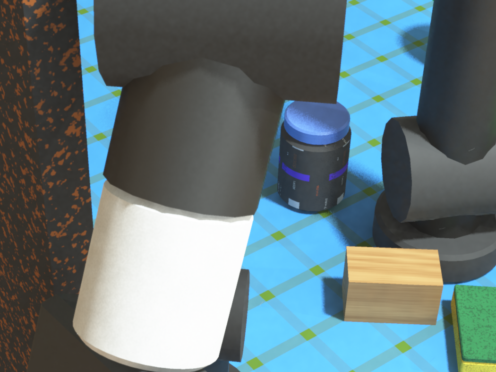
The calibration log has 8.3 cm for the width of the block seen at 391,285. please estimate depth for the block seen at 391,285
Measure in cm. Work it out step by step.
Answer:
Actual span ≈ 8.3 cm (your figure)
Edges: (342, 283), (442, 287)
Apparent span = √((442 − 342)² + (287 − 283)²) = 100 px
Focal length ≈ 1140 px
Distance = focal length × actual span ÷ apparent span = 1140 × 8.3 ÷ 100 = 94.6 cm
